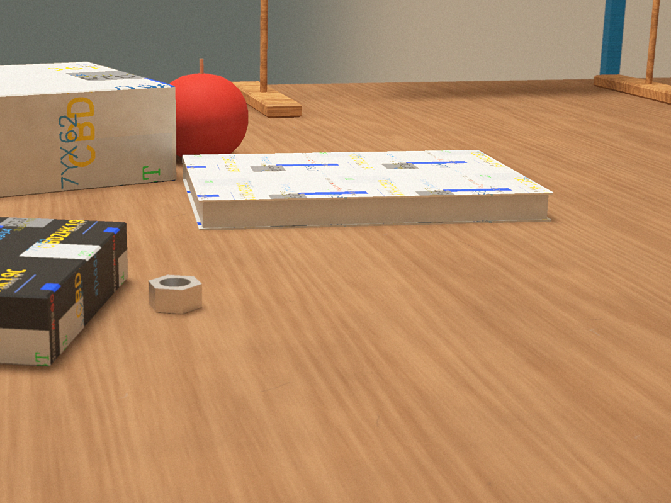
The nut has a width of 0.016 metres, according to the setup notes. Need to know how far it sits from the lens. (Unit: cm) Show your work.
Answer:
True span ≈ 1.6 cm (from the question)
Edges: (148, 294), (201, 294)
Span in the image = 201 - 148 = 53 px
Focal length ≈ 1140 px
Distance from the camera = focal length · true span / span in the image = 1140 · 1.6 / 53 = 34.4 cm
